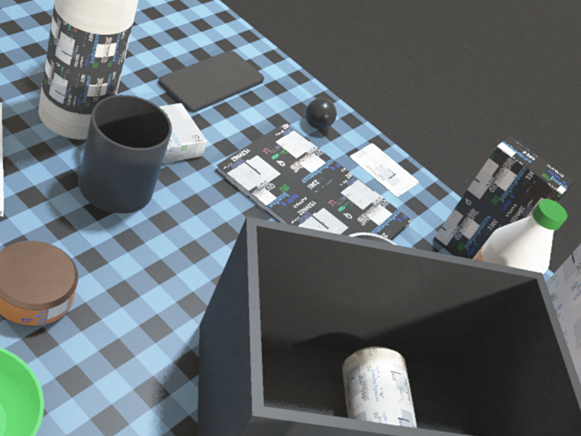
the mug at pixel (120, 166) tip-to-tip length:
132 millimetres.
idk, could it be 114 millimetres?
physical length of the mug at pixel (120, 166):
132 millimetres.
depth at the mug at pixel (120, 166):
881 millimetres.
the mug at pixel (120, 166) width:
84 millimetres.
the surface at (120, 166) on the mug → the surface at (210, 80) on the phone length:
299 millimetres.
